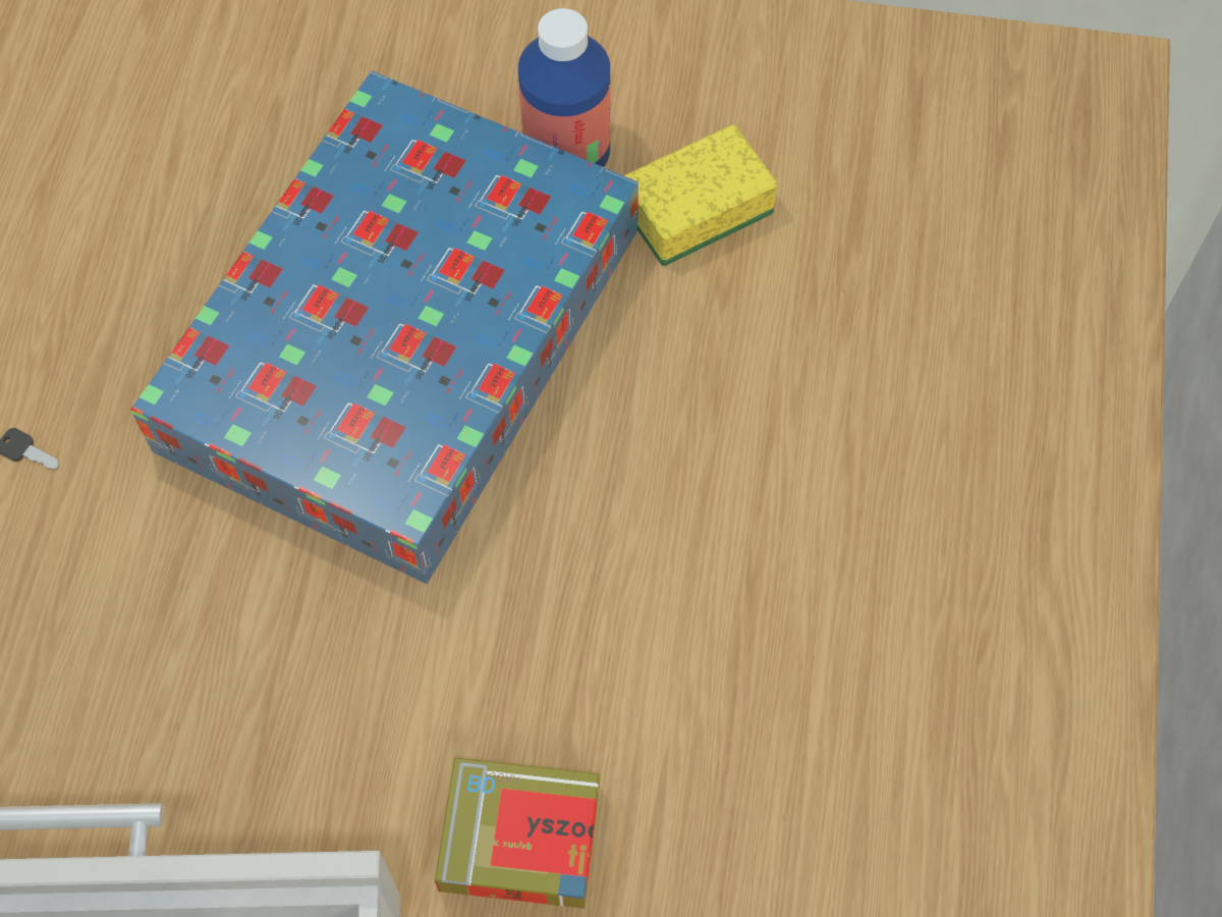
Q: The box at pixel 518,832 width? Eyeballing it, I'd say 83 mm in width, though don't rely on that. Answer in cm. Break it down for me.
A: Distance ≈ 95.9 cm
Endpoints: (444, 824), (592, 841)
Apparent size = √((592 - 444)² + (841 - 824)²) = 149 px
Focal length ≈ 1780 px
Real size = distance · apparent size / focal length = 95.9 · 149 / 1780 = 8.0 cm
